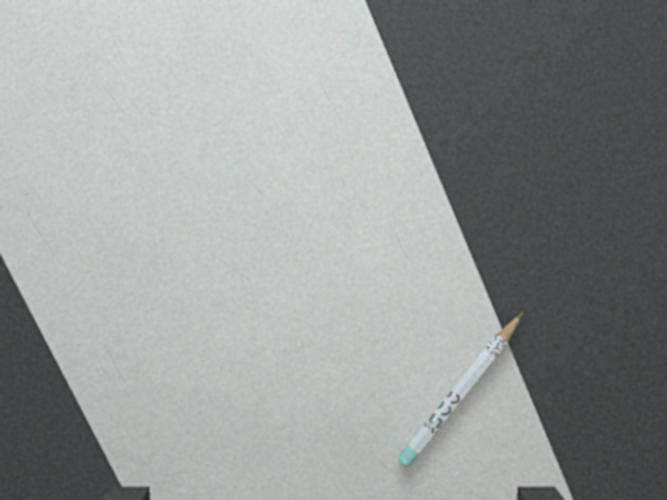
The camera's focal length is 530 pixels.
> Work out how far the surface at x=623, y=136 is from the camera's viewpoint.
9.8 inches
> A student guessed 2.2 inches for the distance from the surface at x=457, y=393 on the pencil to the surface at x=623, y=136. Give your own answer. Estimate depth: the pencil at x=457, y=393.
10.1 inches
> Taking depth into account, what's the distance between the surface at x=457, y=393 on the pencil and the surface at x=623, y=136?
5.7 inches
